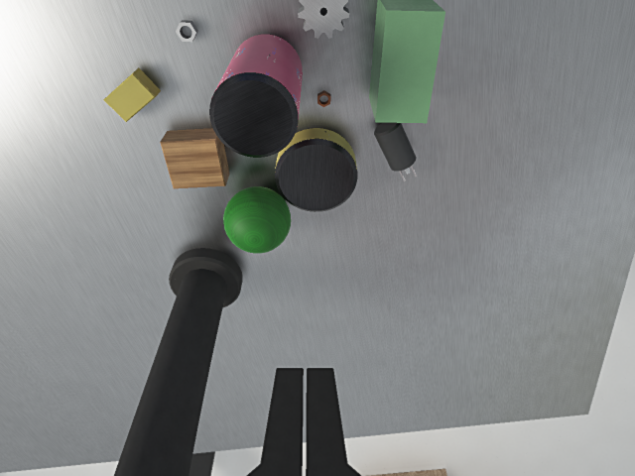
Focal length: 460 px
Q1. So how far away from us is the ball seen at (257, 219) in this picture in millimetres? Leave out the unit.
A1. 462

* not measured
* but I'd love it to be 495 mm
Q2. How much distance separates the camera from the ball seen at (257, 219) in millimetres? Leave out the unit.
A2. 462

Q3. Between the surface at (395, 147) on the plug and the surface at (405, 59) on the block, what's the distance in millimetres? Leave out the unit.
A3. 101

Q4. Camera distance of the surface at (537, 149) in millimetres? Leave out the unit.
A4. 487

